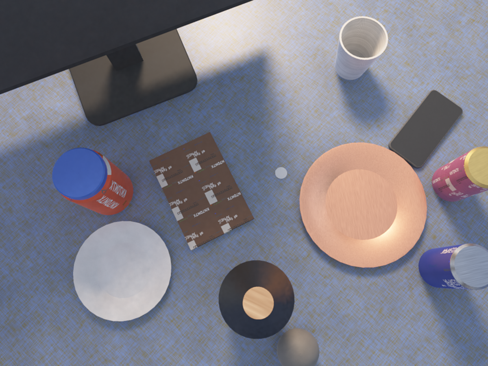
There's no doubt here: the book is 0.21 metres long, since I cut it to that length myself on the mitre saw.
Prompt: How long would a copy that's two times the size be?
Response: 0.42 metres

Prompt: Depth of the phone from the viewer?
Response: 0.892 metres

